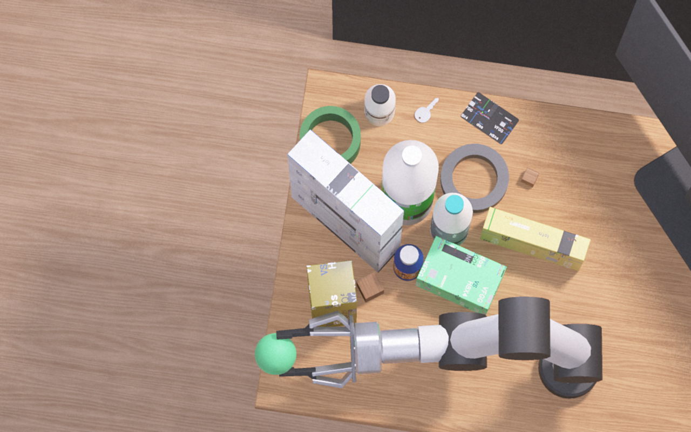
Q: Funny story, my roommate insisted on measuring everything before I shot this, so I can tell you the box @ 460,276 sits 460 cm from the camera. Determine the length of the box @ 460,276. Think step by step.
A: Depth = 460.0 cm (from the question)
Edges: (425, 260), (496, 291)
Size in the image = sqrt((496 - 425)**2 + (291 - 260)**2) = 77 px
Focal length ~ 2340 px
Real size = depth * size in the image / focal length = 460.0 * 77 / 2340 = 15.1 cm
